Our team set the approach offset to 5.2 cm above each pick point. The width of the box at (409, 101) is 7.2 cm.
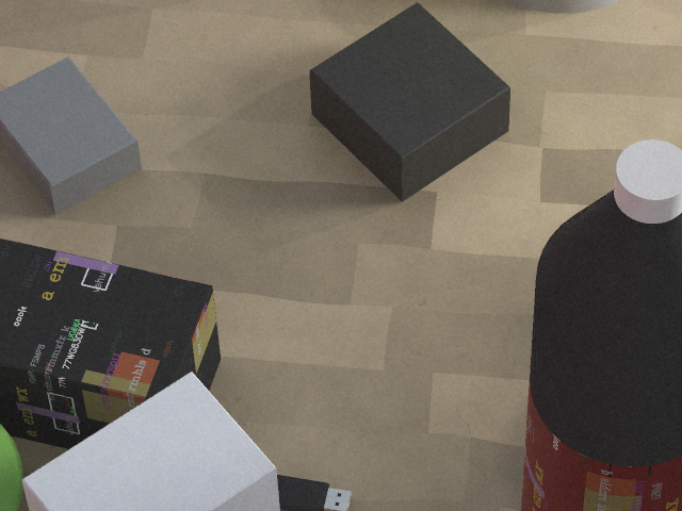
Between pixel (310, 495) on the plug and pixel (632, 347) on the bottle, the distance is 23.5 cm.
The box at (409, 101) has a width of 7.2 cm.
